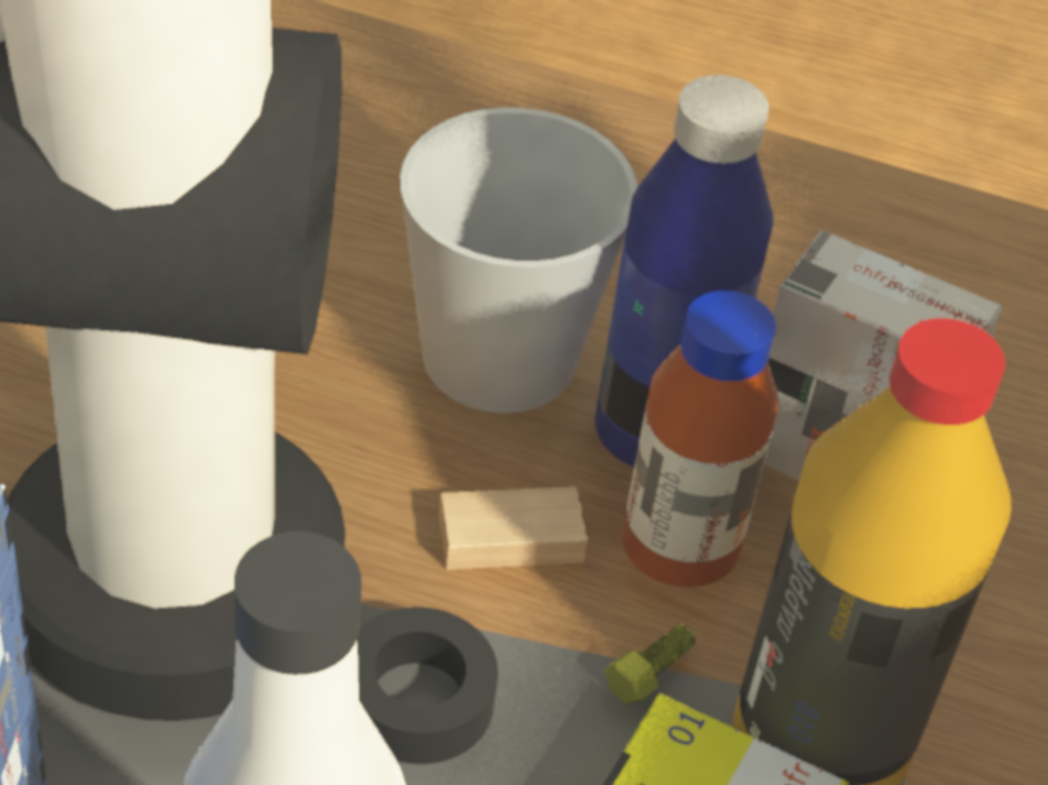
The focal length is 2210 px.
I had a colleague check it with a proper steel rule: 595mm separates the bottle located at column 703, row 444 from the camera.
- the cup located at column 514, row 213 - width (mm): 59
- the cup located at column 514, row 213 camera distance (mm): 688
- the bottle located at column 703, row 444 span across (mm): 34
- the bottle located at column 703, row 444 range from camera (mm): 595
